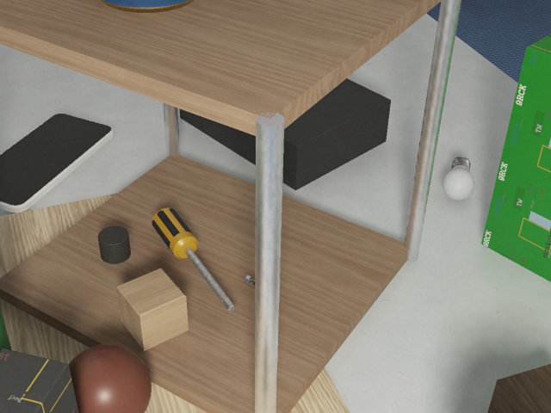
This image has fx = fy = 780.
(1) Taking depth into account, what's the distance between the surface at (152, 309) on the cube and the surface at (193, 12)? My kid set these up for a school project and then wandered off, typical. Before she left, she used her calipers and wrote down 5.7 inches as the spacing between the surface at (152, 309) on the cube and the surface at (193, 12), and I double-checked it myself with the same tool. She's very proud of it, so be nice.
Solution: 5.7 inches
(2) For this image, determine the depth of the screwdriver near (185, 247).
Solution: 17.4 inches
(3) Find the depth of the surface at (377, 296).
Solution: 17.2 inches
